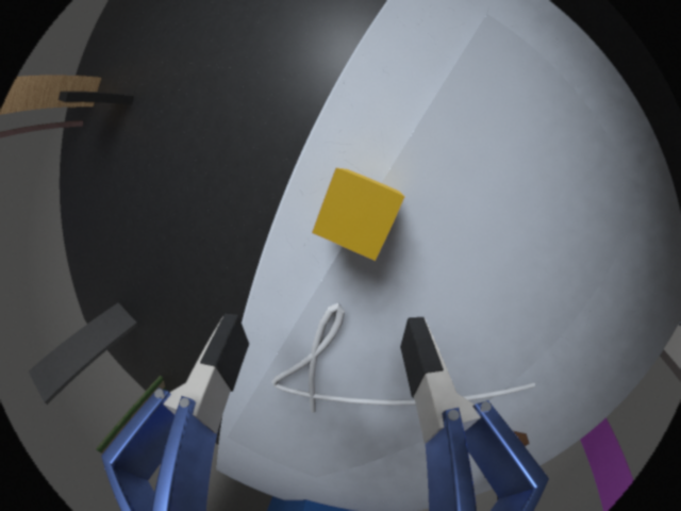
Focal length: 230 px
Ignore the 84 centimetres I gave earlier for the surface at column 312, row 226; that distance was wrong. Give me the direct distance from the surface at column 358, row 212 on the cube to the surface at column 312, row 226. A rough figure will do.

roughly 5 centimetres

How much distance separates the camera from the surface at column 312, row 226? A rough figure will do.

Around 14 centimetres.

